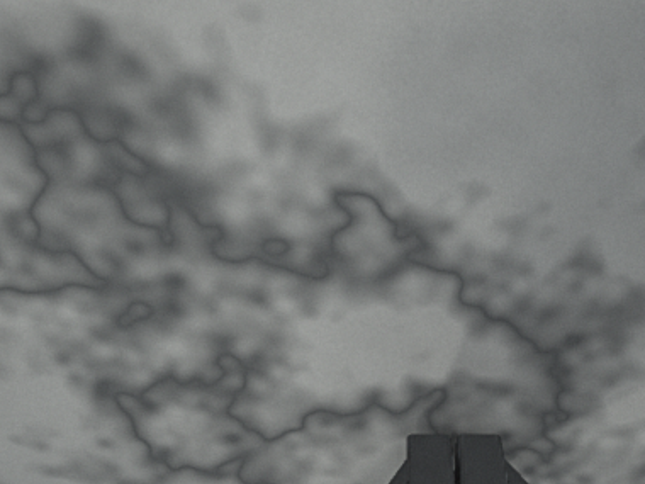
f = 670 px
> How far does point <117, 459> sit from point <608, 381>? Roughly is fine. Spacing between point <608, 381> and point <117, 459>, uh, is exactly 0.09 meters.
0.09 meters
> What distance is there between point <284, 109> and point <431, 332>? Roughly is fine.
0.04 meters
